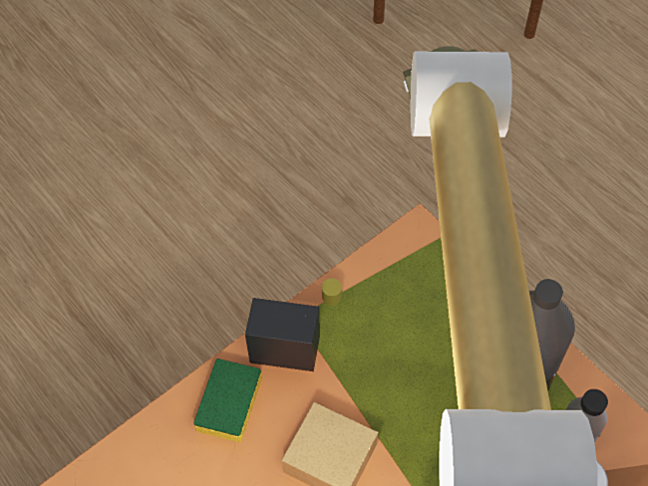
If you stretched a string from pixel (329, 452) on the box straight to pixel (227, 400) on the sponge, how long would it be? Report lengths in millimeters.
158 mm
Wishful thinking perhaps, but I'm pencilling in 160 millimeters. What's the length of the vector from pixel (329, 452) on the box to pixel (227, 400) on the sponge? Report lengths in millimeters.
158 mm
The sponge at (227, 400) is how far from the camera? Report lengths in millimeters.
1348 mm
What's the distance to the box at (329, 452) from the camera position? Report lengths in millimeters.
1290 mm
